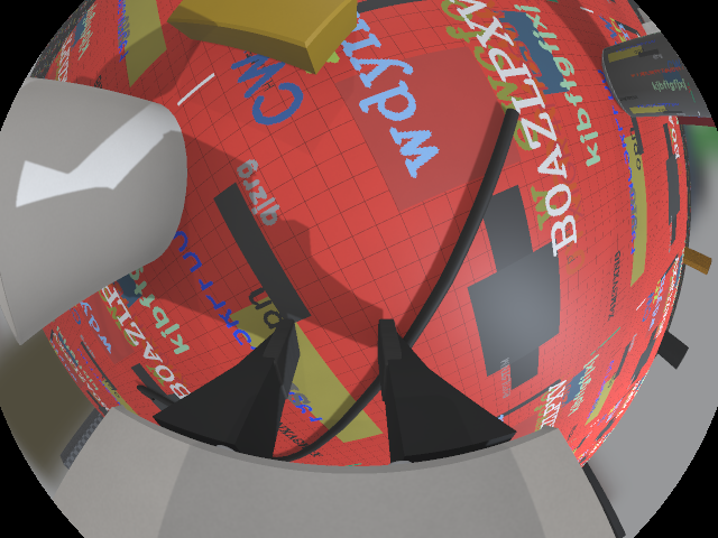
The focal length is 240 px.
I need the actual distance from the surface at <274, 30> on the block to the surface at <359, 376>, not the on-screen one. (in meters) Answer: 0.151
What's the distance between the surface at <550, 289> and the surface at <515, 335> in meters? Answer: 0.033
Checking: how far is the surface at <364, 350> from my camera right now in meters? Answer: 0.11
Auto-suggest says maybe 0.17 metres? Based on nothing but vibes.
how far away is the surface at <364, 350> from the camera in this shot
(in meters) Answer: 0.11
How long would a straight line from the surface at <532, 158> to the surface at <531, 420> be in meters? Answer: 0.22
